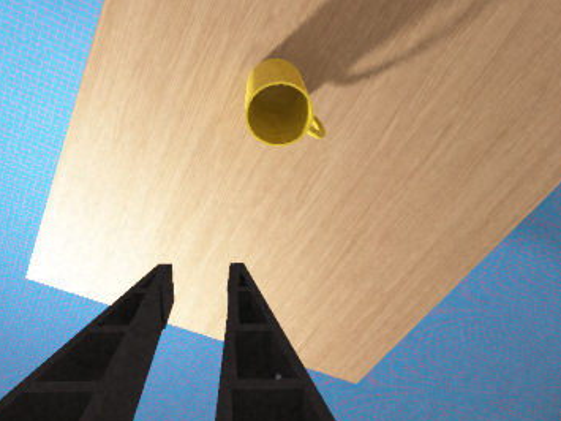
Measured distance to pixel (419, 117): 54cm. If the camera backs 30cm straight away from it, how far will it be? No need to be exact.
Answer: 84cm
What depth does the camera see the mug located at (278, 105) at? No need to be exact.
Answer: 51cm
